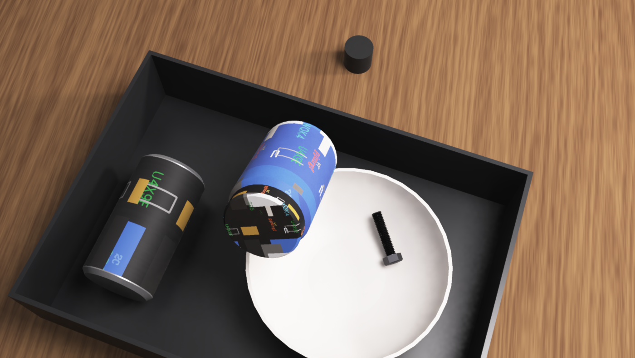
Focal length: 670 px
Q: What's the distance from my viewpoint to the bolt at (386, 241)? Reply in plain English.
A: The distance from the camera to the bolt at (386, 241) is 62.5 centimeters.
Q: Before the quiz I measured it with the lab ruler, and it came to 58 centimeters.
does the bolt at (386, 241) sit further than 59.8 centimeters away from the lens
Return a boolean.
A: false
